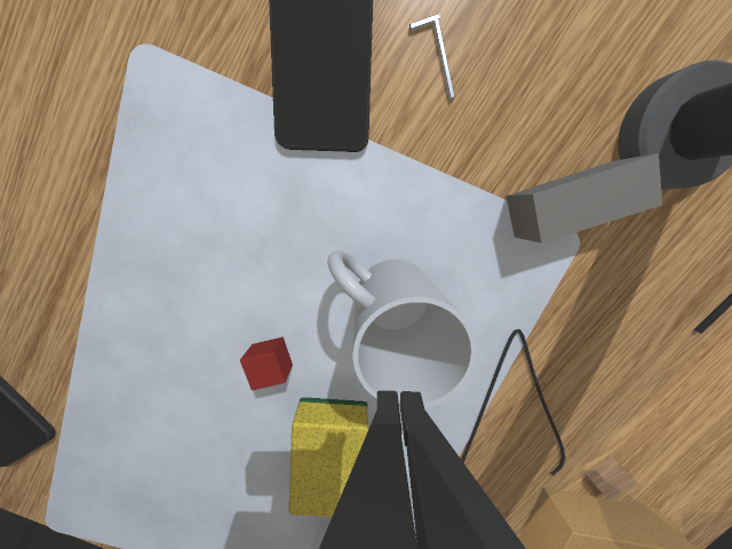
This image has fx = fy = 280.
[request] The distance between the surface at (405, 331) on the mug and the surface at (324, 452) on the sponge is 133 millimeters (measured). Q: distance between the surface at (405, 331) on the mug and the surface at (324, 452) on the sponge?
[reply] 133 millimeters
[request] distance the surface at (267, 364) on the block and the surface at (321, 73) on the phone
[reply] 236 millimeters
